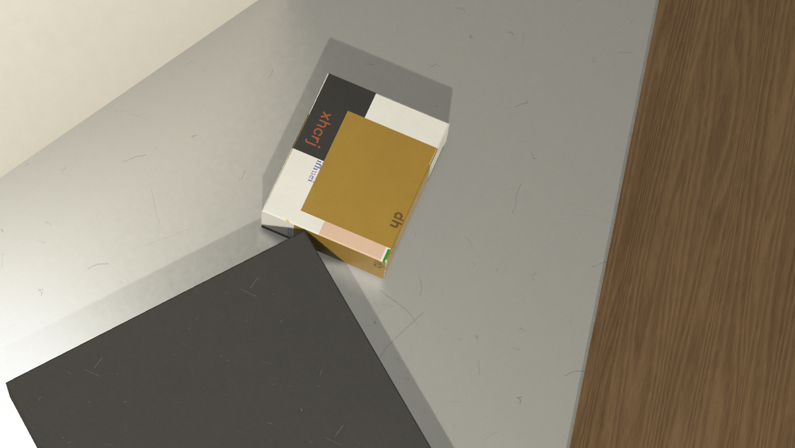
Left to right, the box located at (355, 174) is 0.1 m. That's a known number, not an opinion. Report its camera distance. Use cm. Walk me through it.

Physical span = 10.0 cm (given)
Edges: (292, 146), (416, 203)
Span in the image = sqrt((416 - 292)**2 + (203 - 146)**2) = 136 px
Focal length ~ 2610 px
Depth = focal length * physical span / span in the image = 2610 * 10.0 / 136 = 191.9 cm
